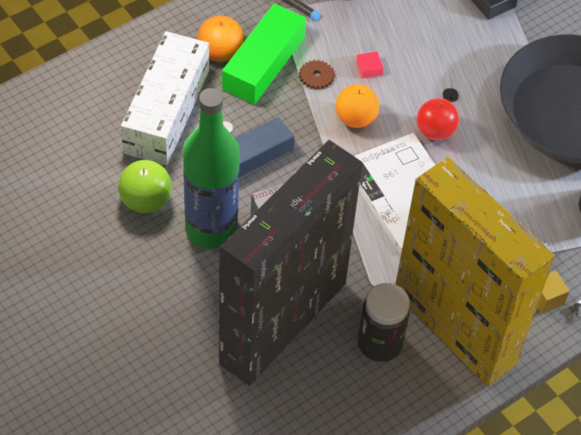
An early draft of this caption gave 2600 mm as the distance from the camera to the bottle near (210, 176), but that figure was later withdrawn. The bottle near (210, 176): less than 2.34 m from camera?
Yep.
